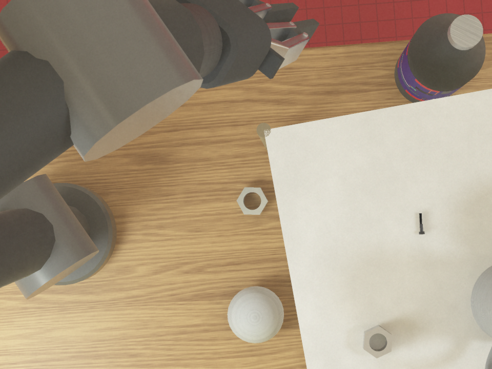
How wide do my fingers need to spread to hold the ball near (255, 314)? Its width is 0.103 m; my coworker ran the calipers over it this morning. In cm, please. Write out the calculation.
Real span: about 10.3 cm, as given
So the width is 10.3 cm.
